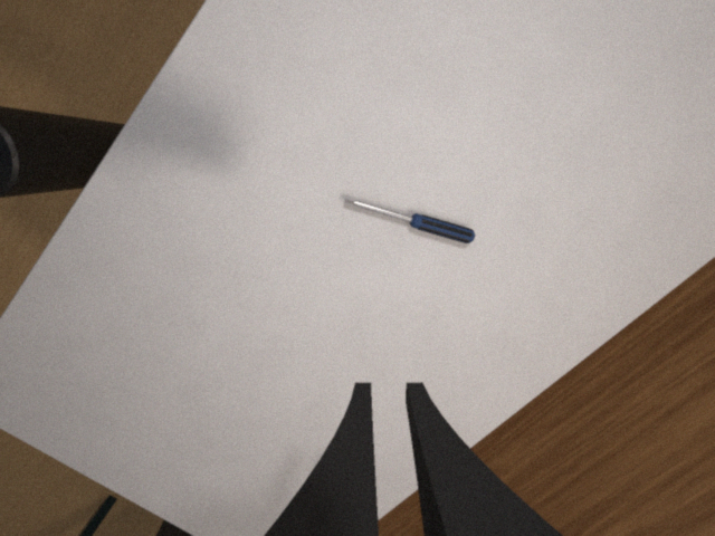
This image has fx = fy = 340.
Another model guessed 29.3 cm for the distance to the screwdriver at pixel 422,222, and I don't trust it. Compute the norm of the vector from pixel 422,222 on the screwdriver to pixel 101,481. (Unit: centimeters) 56.5
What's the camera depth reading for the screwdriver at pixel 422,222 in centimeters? 34.9
